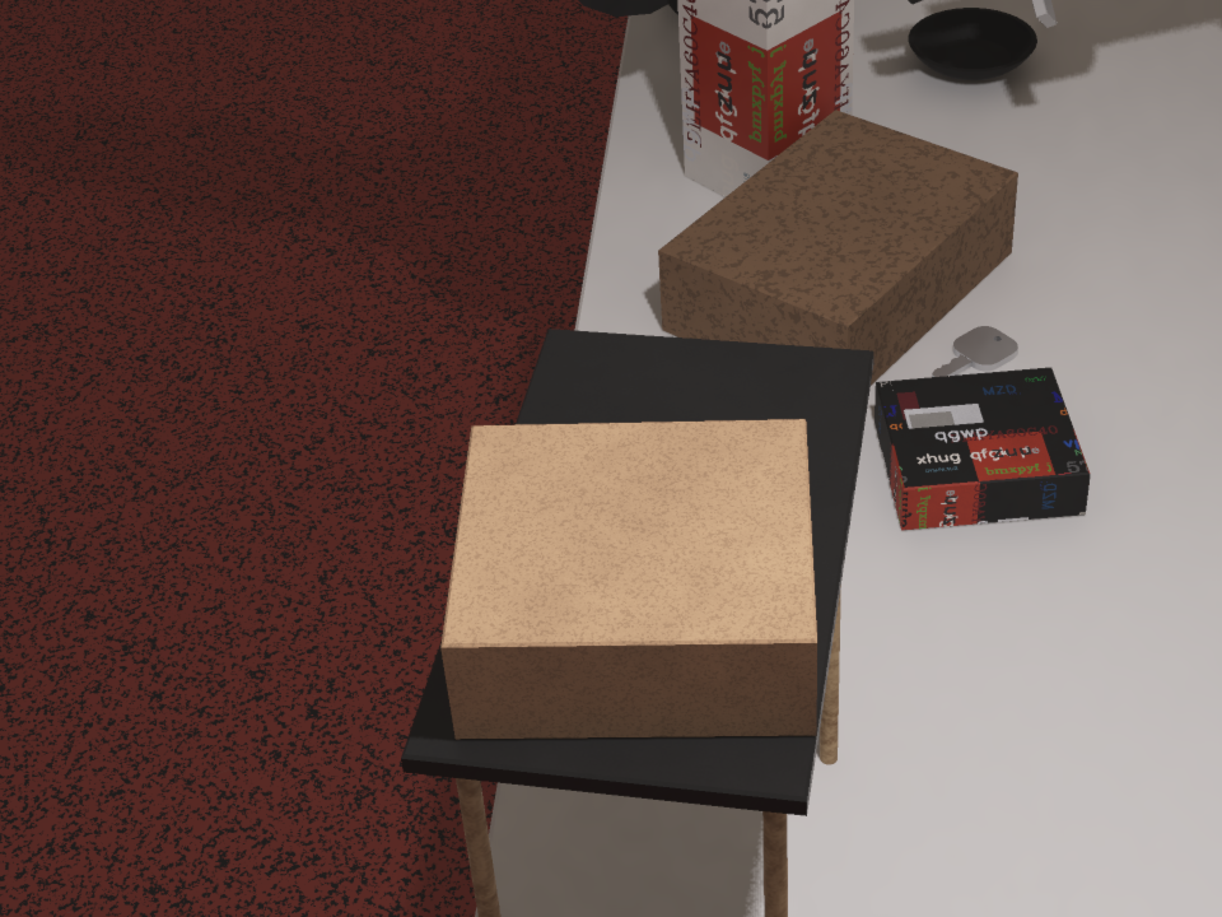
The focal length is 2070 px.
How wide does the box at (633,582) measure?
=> 10.2 centimeters
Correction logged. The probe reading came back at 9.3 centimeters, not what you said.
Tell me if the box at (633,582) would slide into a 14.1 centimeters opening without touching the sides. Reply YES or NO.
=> YES
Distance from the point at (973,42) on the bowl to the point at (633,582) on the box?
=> 68.2 centimeters
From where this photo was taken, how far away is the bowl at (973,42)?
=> 113 centimeters
